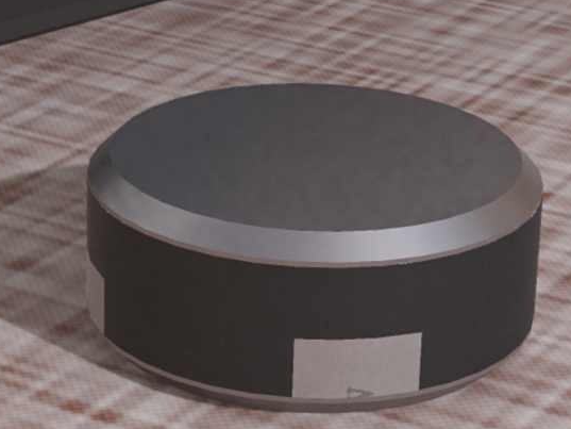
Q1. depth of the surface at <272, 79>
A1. 63.1 cm

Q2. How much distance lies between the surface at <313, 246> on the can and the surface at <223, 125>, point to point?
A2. 5.6 cm

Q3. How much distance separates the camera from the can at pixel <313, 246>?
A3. 45.1 cm

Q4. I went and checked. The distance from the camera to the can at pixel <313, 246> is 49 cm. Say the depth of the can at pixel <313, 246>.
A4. 49 cm

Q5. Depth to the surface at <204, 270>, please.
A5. 49.5 cm

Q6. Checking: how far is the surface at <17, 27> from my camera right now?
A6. 70.3 cm

